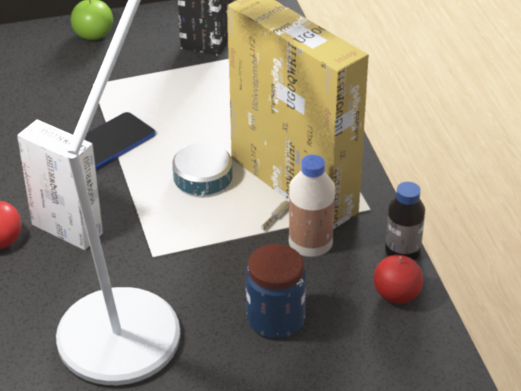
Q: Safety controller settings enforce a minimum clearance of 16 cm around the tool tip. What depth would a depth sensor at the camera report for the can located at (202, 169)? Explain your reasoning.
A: Physical size ≈ 8.2 cm
Endpoints: (173, 170), (231, 167)
Size in pixels = √((231 − 173)² + (170 − 167)²) = 58 px
Focal length ≈ 1200 px
Distance = focal length × physical size / size in pixels = 1200 × 8.2 / 58 = 169.7 cm
